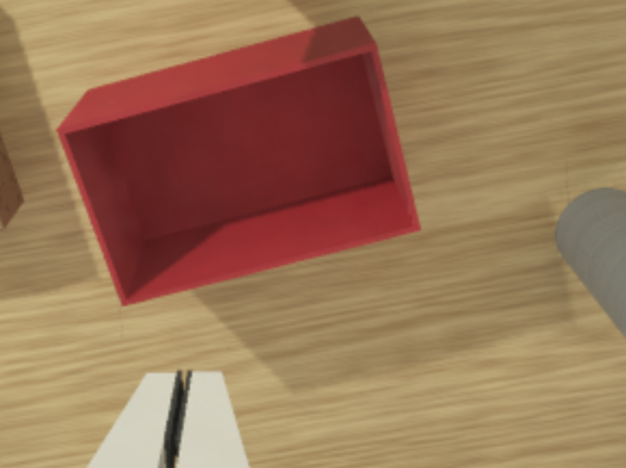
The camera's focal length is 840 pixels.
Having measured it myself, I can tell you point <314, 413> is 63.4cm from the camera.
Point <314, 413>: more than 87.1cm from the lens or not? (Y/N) N
